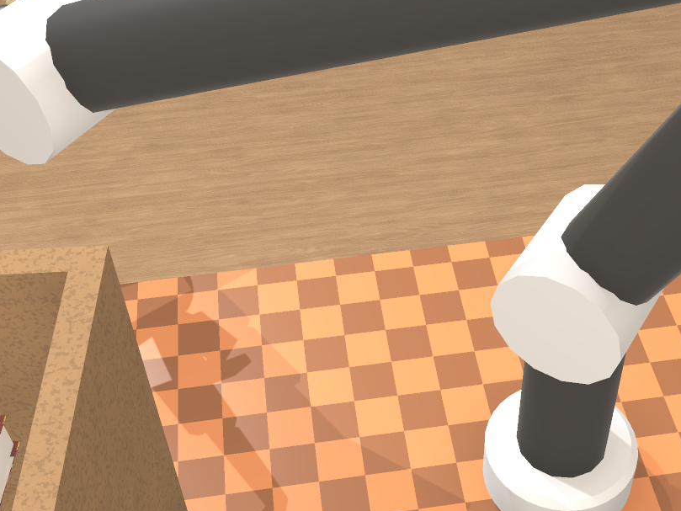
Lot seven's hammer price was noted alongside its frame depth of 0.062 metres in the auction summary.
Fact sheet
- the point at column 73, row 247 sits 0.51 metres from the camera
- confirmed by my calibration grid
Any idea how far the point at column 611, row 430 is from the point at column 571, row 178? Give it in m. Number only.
1.553
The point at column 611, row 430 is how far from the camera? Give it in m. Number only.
0.675
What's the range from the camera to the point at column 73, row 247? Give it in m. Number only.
0.51
